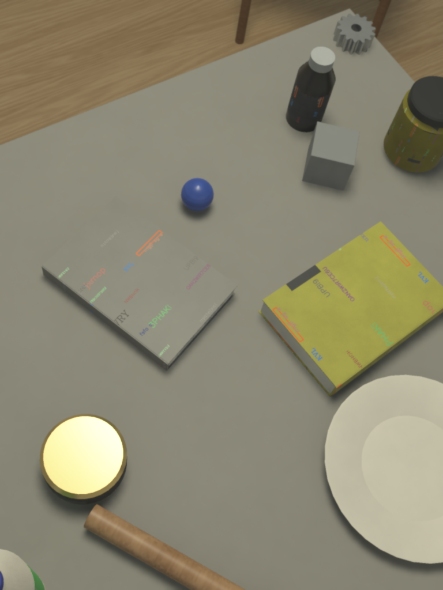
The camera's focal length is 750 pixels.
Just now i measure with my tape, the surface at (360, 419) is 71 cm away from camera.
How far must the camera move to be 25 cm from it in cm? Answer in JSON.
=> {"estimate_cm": 46}
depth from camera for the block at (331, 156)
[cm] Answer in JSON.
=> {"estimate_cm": 80}
